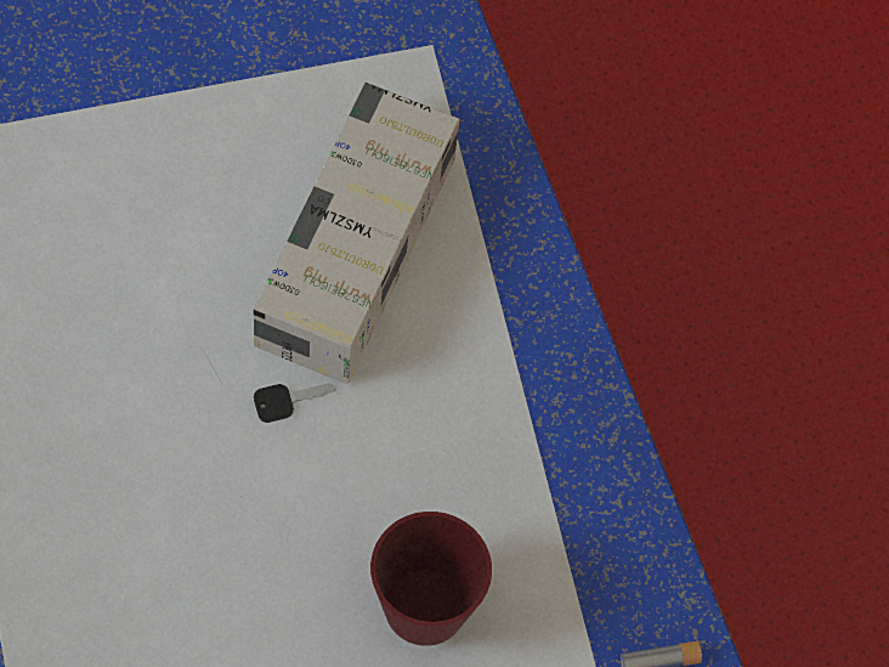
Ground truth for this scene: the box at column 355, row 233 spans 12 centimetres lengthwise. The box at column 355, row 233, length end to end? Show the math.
Real size ≈ 12.0 cm, as given
Answer: 12.0 cm
